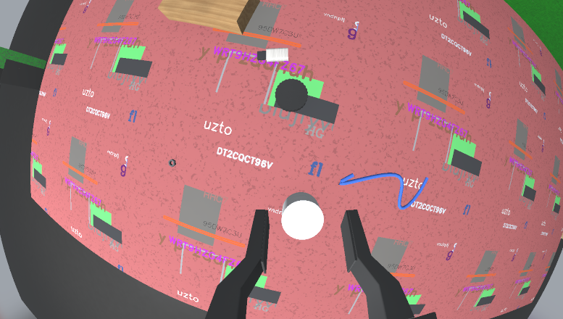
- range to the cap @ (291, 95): 26 cm
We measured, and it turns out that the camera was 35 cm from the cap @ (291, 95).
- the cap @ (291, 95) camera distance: 35 cm
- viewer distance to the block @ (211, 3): 31 cm
